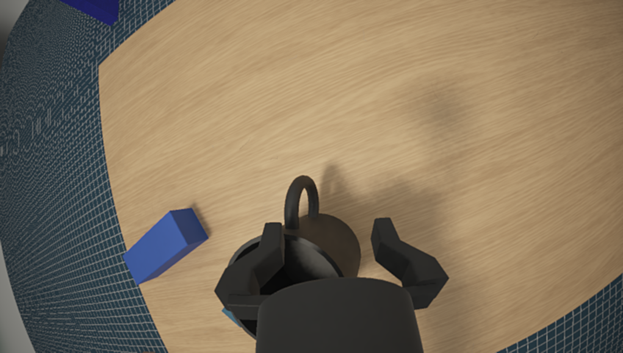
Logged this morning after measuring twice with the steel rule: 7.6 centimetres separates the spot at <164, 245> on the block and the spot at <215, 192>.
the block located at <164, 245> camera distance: 24.2 centimetres
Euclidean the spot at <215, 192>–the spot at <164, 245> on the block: 7.6 centimetres
